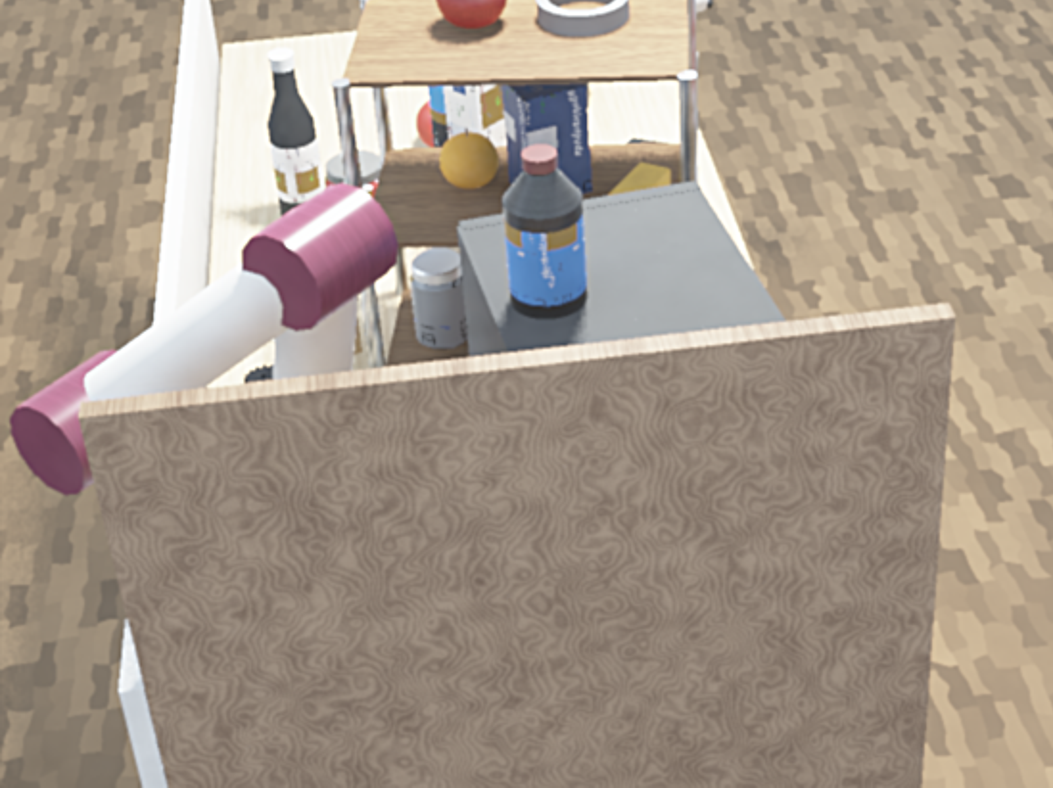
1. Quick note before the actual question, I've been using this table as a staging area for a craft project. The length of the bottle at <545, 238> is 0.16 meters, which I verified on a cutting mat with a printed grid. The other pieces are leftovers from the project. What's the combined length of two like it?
That comes to 0.32 meters.
